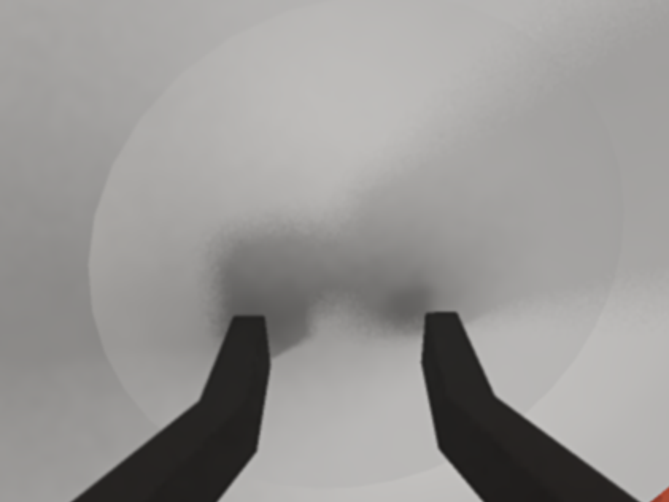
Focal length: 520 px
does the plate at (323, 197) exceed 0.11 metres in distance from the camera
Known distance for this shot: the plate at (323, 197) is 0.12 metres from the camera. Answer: yes
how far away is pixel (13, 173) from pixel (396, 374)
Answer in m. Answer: 0.1 metres
